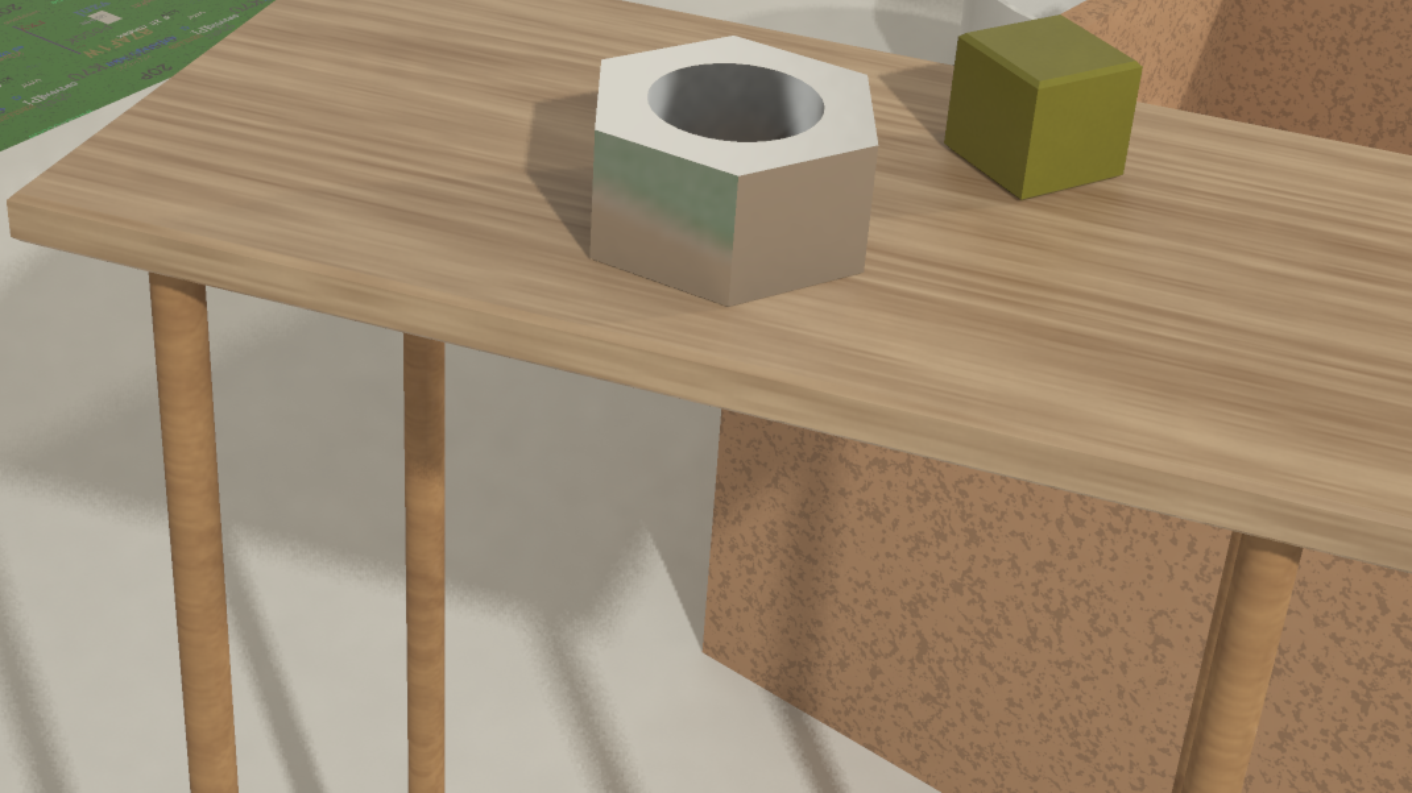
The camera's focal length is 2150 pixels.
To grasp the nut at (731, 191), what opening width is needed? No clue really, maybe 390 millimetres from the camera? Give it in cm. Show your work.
Depth: about 29.3 cm
Edge pixels: (593, 158), (873, 184)
Apparent size = sqrt((873 - 593)^2 + (184 - 158)^2) = 281 px
Actual size = depth * apparent size / focal length = 29.3 * 281 / 2150 = 3.8 cm
